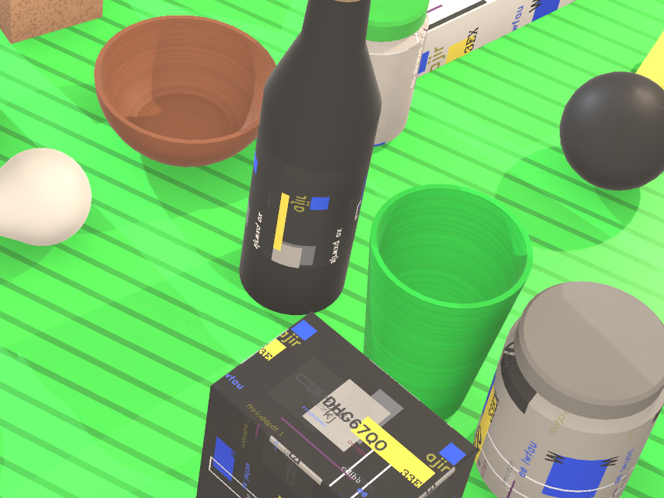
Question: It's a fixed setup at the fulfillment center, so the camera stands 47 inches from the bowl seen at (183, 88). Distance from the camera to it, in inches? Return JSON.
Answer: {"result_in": 47}

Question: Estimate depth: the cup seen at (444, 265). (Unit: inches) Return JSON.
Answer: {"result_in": 40.7}

